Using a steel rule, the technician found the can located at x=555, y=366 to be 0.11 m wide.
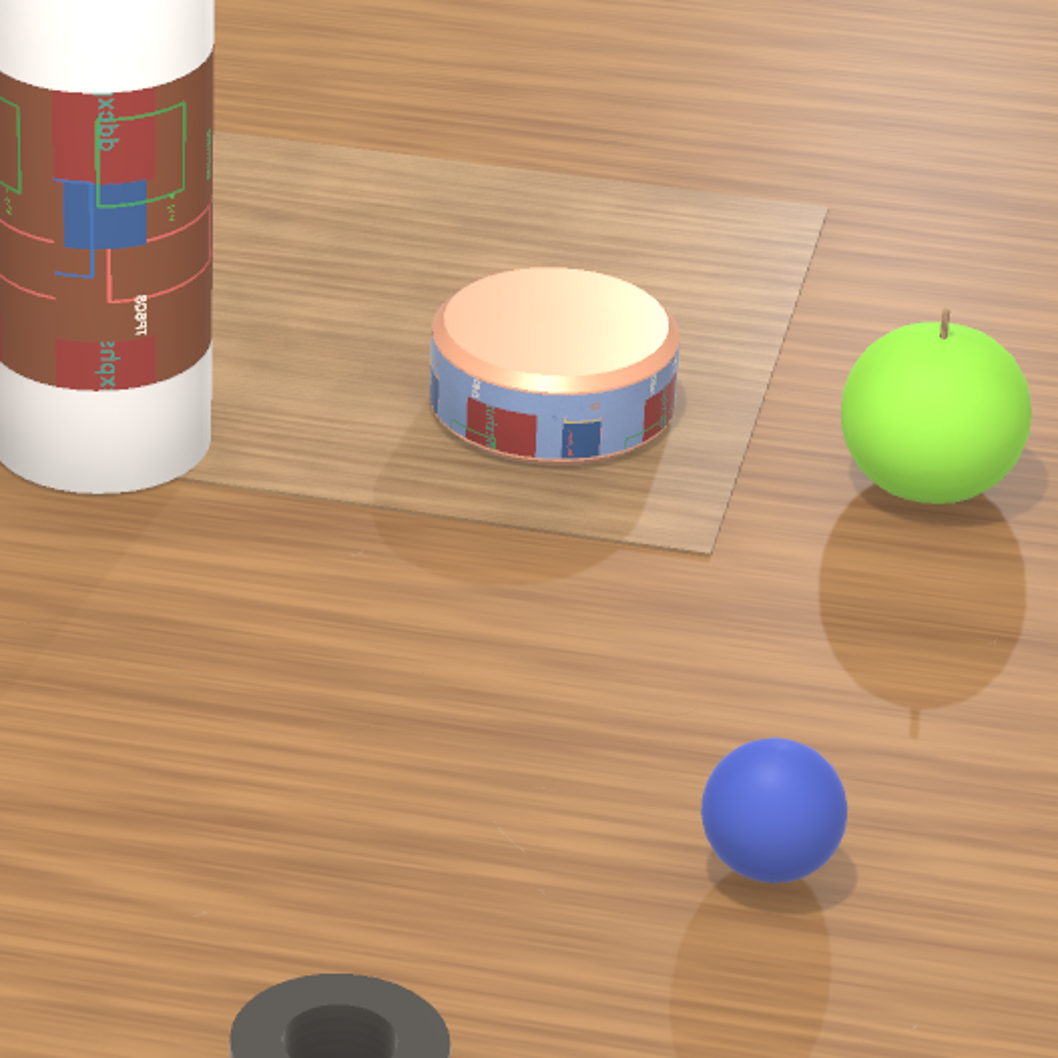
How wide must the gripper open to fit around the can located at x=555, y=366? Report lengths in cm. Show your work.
True size ≈ 11.0 cm (as stated)
Answer: 11.0 cm
